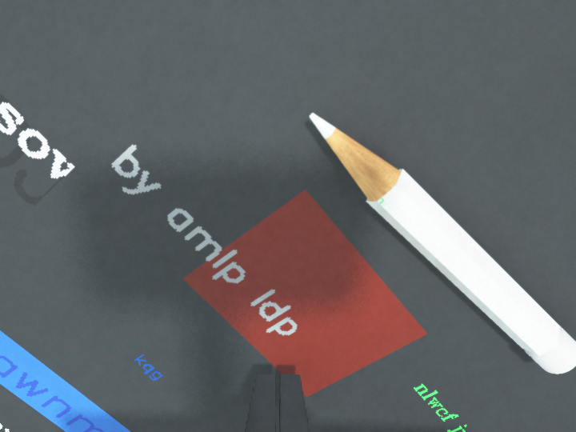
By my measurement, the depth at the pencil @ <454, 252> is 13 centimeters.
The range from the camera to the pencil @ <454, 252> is 13 centimeters.
